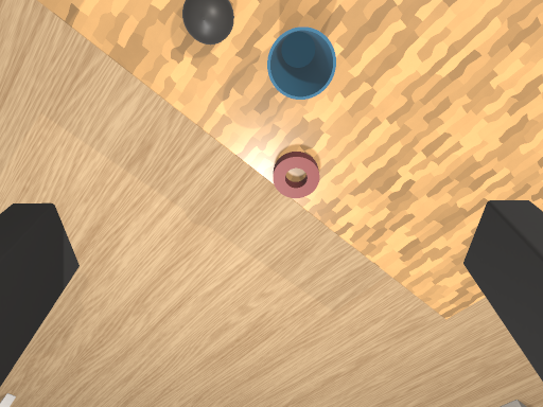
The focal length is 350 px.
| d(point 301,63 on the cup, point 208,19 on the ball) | 125 millimeters |
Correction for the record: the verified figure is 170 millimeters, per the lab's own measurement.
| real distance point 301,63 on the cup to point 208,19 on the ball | 170 millimeters |
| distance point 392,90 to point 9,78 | 1549 millimeters |
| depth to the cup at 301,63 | 592 millimeters |
